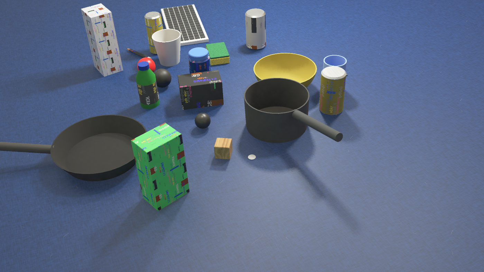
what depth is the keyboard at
1.92 m
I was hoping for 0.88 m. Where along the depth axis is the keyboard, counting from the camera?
1.92 m
